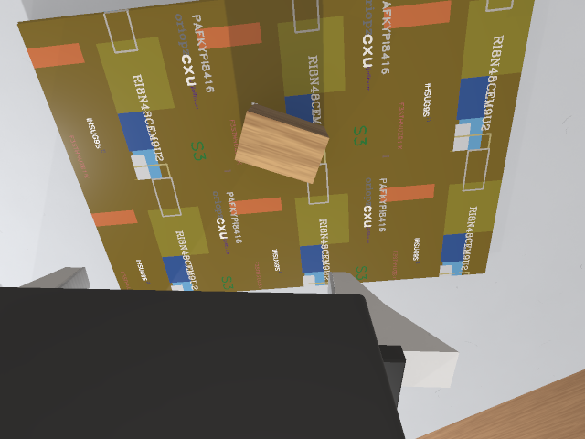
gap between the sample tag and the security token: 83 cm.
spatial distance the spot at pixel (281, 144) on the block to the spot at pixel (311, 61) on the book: 4.7 cm
